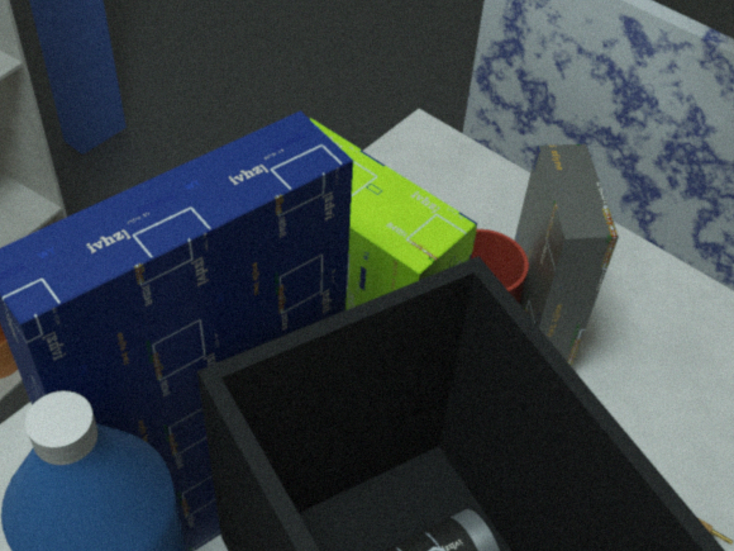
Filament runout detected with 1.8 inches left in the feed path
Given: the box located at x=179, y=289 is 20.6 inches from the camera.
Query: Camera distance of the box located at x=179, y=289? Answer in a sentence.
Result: The box located at x=179, y=289 sits 20.6 inches from the camera.
